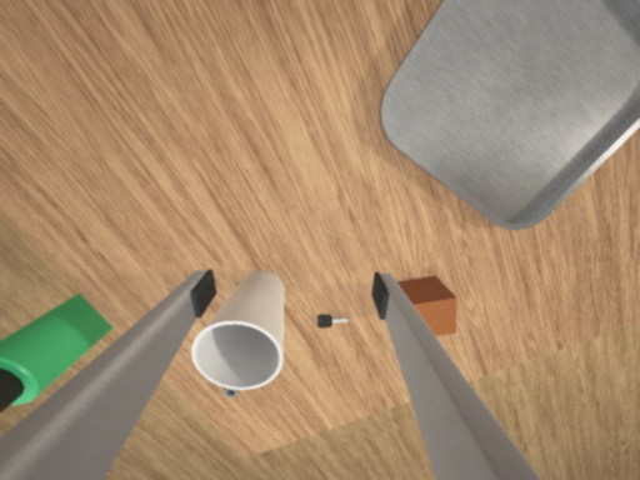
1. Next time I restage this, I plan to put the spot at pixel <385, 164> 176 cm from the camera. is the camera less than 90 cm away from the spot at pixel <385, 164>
Yes
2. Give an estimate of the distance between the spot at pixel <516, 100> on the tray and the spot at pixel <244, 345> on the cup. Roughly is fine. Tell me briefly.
~36 cm
